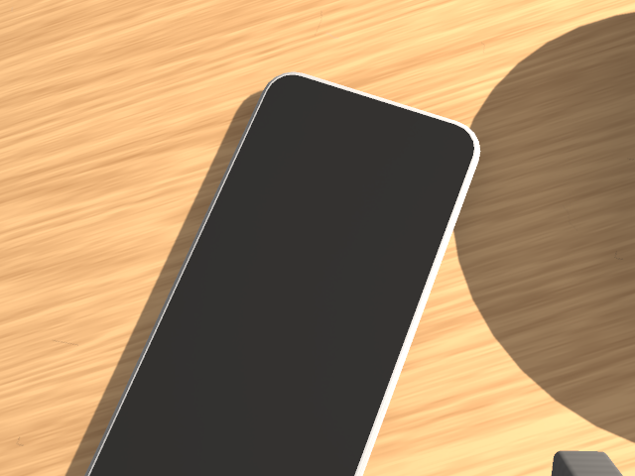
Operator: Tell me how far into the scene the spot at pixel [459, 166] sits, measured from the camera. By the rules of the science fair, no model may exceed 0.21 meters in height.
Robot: 0.174 meters
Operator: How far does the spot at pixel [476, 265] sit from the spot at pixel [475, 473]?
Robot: 0.057 meters
